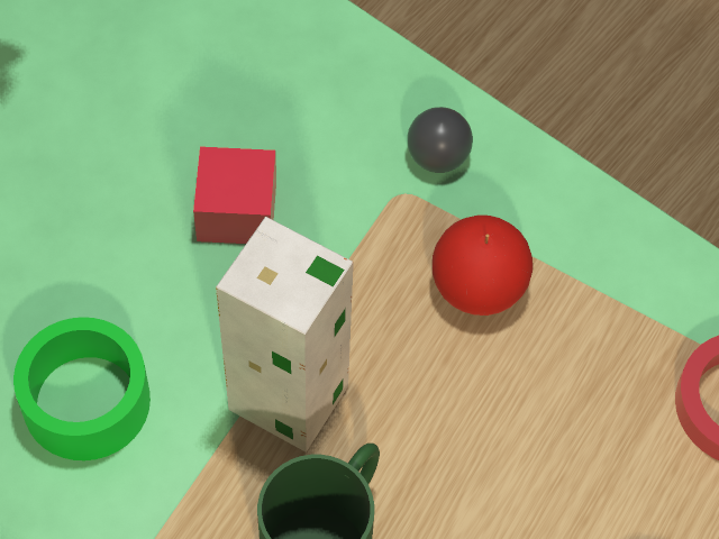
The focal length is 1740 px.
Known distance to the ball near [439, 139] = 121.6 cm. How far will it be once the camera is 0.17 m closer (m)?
1.046
